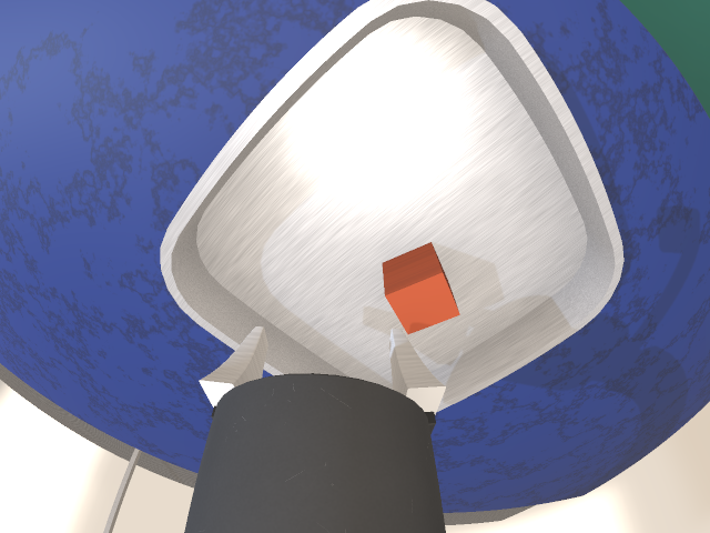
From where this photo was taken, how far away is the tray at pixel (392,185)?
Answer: 14.7 cm
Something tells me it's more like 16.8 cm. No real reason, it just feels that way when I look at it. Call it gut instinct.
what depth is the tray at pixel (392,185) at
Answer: 14.7 cm
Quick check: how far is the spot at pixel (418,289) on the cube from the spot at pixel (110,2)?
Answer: 22.4 cm
